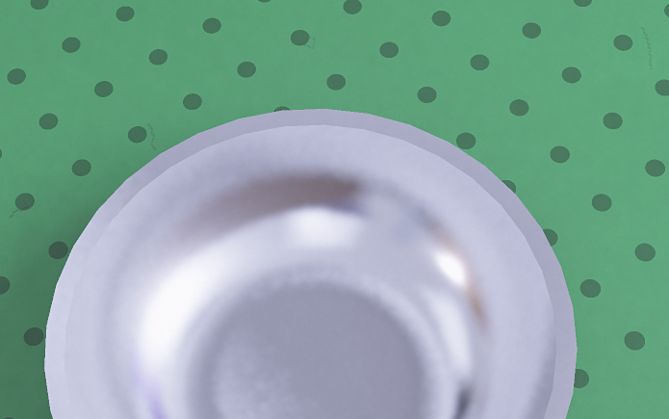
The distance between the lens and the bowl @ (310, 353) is 28.8 centimeters.
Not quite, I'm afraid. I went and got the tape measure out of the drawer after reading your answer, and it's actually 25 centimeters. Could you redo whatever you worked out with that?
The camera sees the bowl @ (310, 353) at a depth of 25 centimeters.
